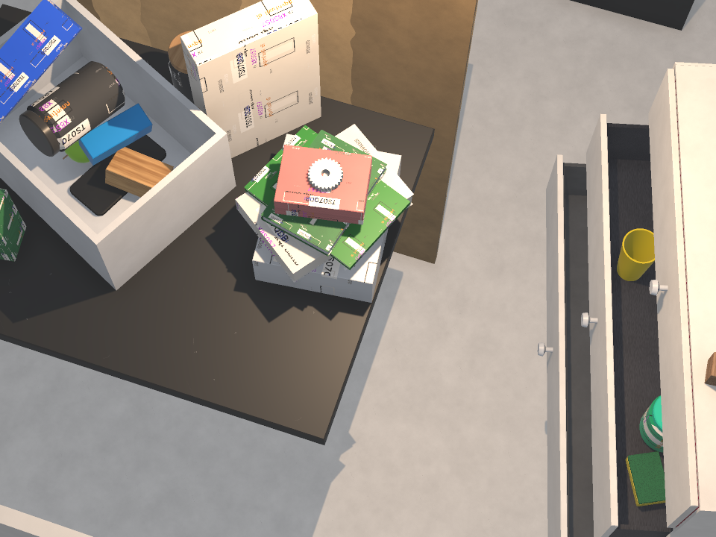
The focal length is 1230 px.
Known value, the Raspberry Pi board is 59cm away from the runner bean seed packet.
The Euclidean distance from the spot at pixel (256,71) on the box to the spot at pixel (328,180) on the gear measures 20cm.
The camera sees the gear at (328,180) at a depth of 181cm.
